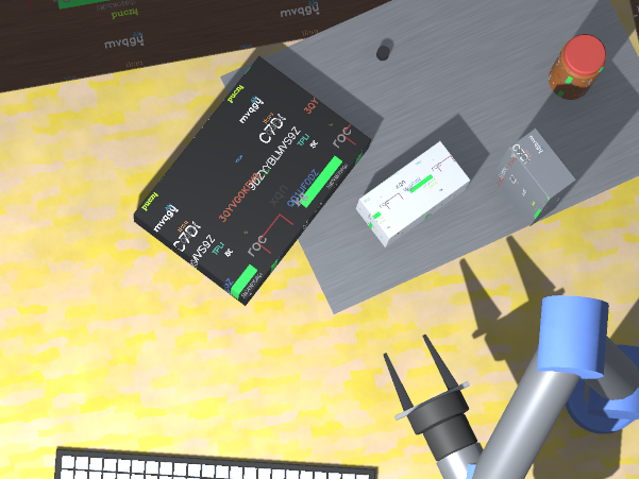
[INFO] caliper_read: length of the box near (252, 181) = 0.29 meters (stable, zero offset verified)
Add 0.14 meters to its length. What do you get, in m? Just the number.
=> 0.43
